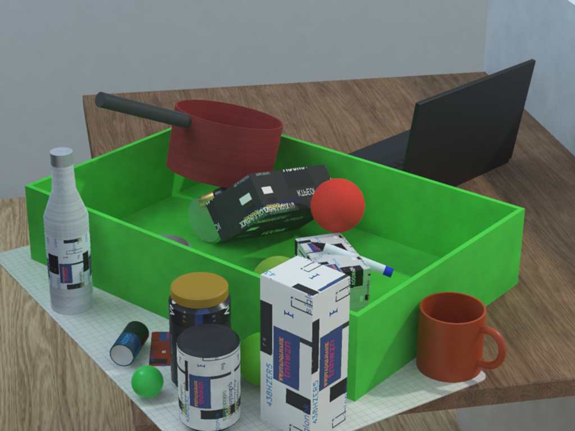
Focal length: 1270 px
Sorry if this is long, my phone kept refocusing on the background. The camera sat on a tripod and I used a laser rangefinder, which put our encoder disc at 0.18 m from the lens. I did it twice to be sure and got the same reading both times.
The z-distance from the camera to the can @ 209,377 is 1.46 m.
